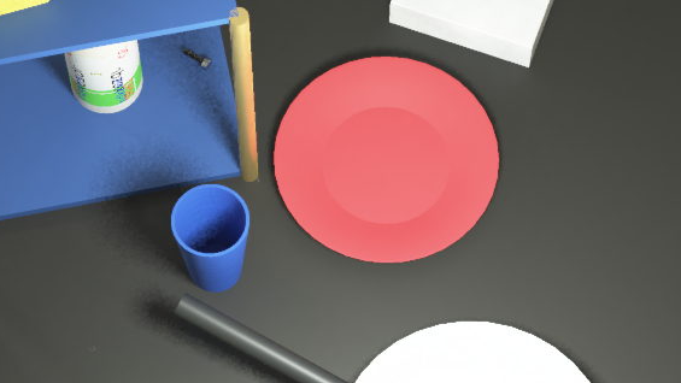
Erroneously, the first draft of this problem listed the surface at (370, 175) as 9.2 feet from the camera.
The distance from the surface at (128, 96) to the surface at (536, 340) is 1.4 feet.
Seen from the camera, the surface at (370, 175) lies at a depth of 7.7 feet.
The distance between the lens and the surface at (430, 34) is 7.9 feet.
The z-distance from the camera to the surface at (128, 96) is 7.7 feet.
